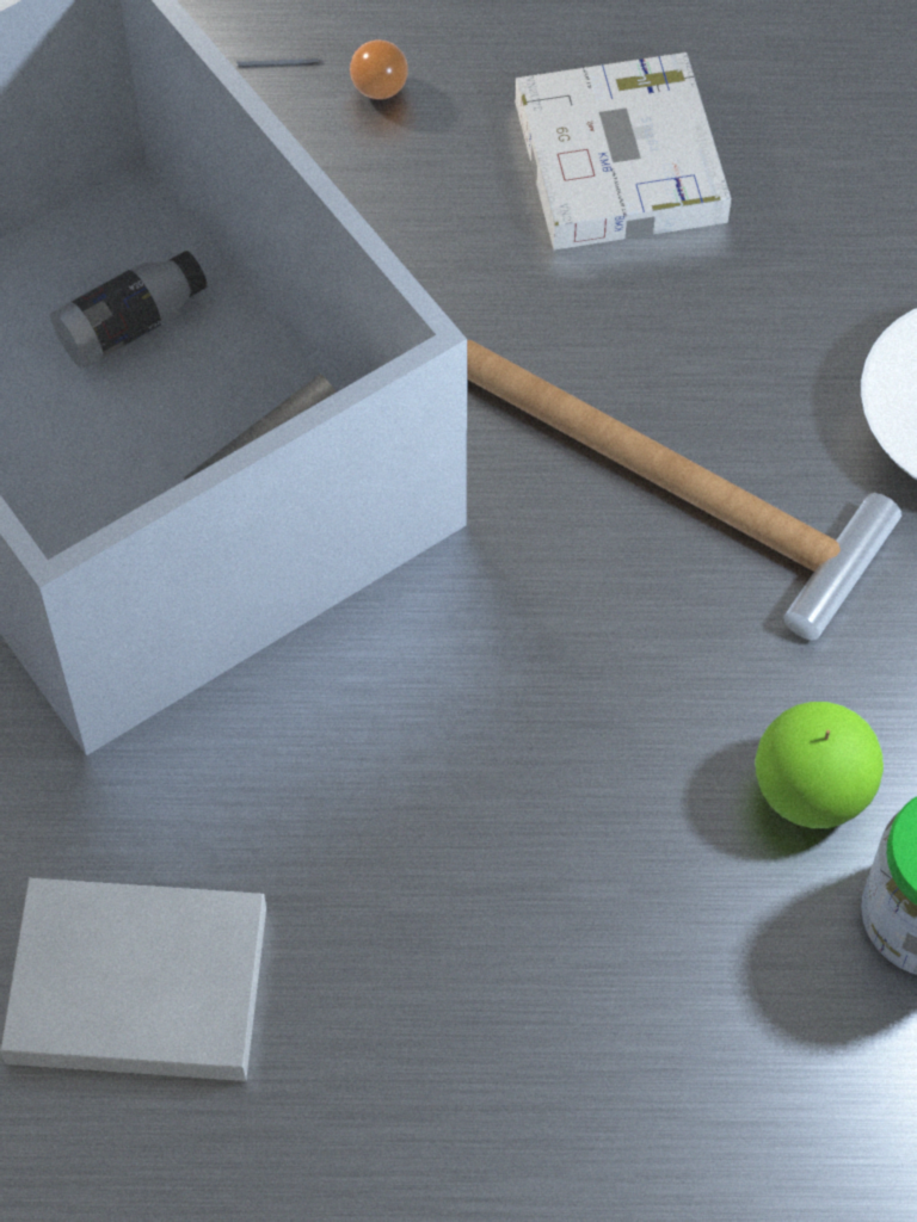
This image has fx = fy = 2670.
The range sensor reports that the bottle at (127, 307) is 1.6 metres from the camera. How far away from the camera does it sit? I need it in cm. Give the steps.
Depth = 160.0 cm (your figure)
No estimate is needed, so the answer is 160.0 cm.
